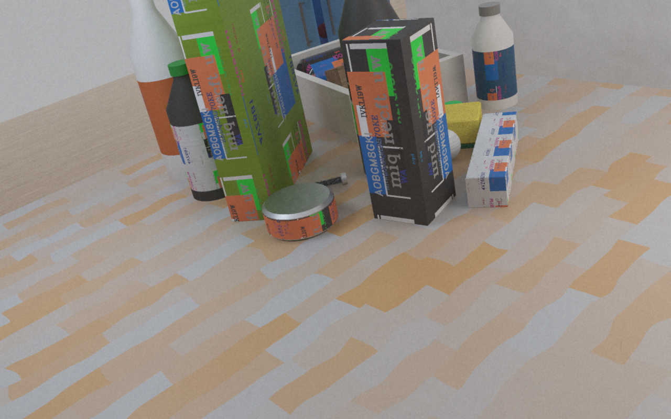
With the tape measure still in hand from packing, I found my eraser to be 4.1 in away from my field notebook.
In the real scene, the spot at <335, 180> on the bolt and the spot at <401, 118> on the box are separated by 8 in, point to point.
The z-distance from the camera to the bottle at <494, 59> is 39 in.
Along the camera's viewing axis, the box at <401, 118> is 28 in out.
